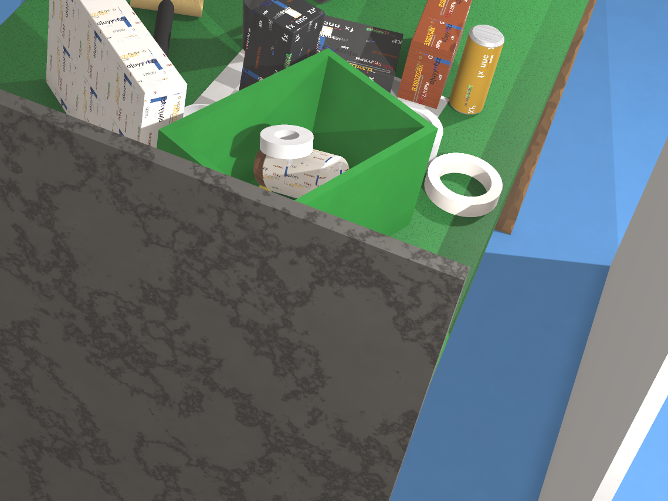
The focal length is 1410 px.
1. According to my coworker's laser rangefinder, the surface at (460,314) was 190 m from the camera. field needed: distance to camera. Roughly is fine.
I think there's been a mix-up: it looks like 2.8 m, not 190 m.
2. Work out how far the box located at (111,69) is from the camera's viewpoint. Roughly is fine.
1.8 m
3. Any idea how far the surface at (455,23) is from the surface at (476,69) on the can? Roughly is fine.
0.1 m
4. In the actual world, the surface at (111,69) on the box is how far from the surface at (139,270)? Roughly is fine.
0.4 m
